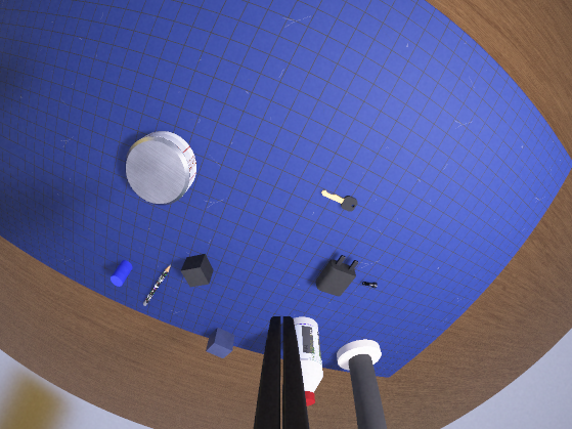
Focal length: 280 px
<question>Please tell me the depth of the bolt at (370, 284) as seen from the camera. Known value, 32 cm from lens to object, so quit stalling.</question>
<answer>32 cm.</answer>
